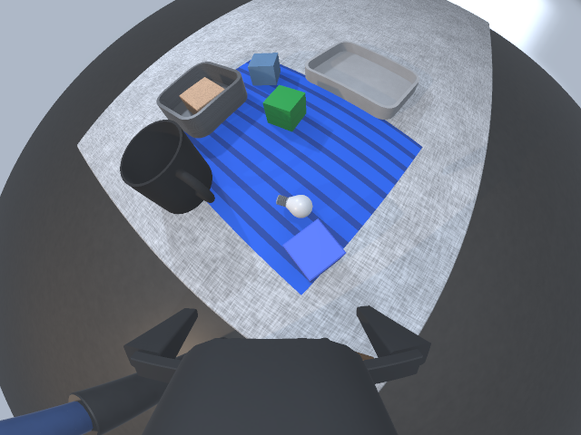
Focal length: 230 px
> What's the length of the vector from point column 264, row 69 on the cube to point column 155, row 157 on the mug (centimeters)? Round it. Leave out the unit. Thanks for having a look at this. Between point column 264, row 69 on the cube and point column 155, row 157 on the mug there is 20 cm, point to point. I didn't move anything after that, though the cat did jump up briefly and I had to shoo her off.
20
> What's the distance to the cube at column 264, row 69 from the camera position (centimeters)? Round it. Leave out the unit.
29
